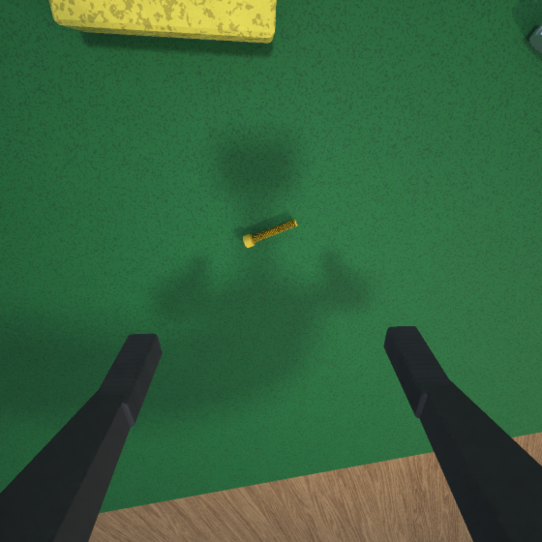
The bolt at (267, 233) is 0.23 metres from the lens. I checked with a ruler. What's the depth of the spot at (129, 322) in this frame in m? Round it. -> about 0.28 metres
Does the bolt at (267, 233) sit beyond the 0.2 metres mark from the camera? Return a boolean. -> true
